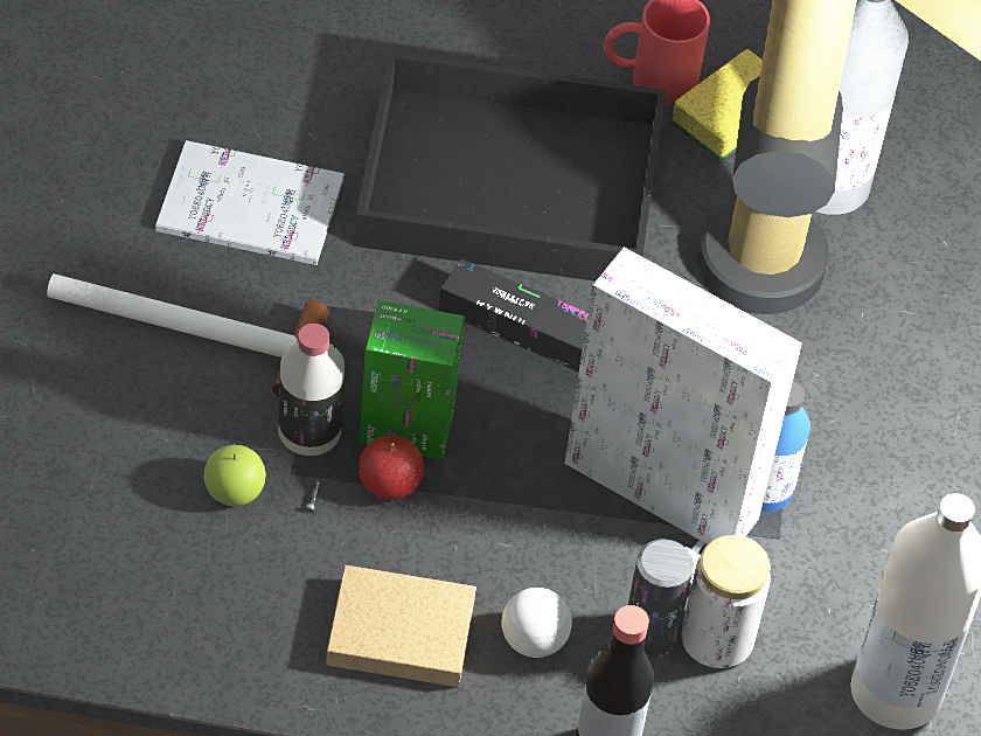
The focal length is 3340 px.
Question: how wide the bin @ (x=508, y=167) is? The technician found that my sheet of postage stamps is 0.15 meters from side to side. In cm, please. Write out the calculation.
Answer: Depth: about 353.4 cm
Edges: (370, 149), (652, 188)
Size in pixels = sqrt((652 - 370)^2 + (188 - 149)^2) = 285 px
True size = depth * size in pixels / focal length = 353.4 * 285 / 3340 = 30.2 cm
